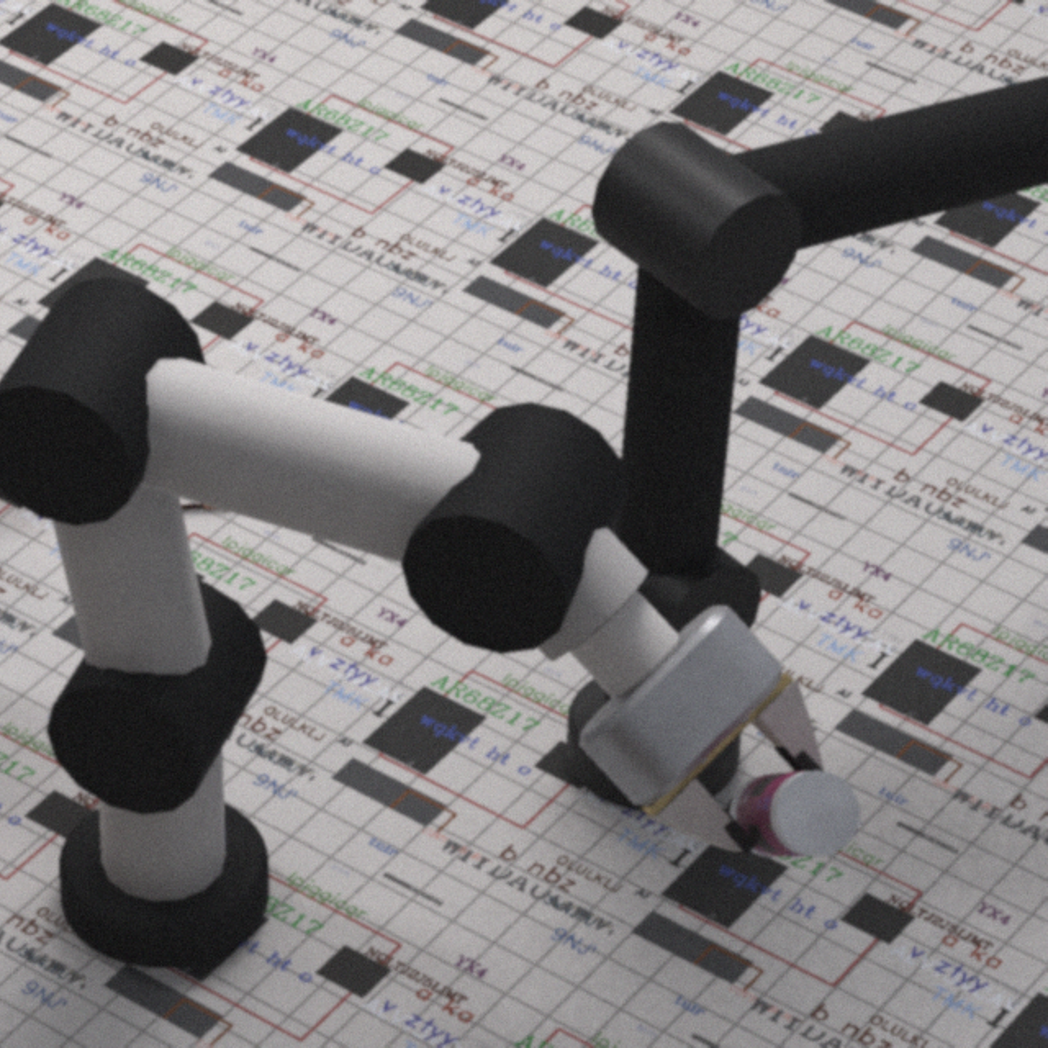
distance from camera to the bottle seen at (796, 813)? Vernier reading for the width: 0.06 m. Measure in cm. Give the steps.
Actual size = 6.0 cm (from the question)
Endpoints: (792, 773), (792, 855)
Size in pixels = 855 - 773 = 82 px
Focal length ≈ 5020 px
Distance from the camera = focal length * actual size / size in pixels = 5020 * 6.0 / 82 = 367.3 cm
